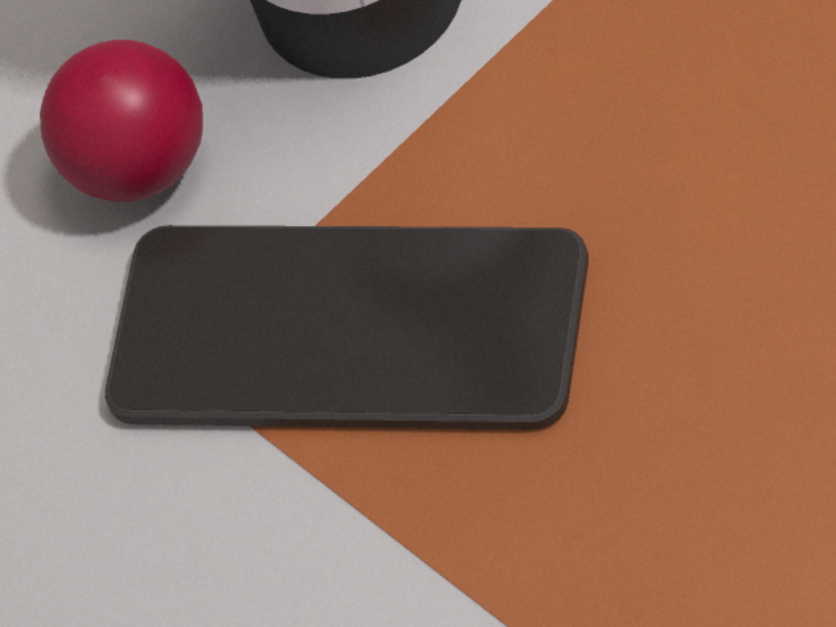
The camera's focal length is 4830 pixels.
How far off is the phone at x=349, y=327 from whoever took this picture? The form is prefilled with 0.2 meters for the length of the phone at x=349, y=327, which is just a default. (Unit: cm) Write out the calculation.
Physical size ≈ 16.2 cm
Edge pixels: (119, 323), (578, 329)
Size in the image = √((578 - 119)² + (329 - 323)²) = 459 px
Distance = focal length × physical size / size in the image = 4830 × 16.2 / 459 = 170.5 cm
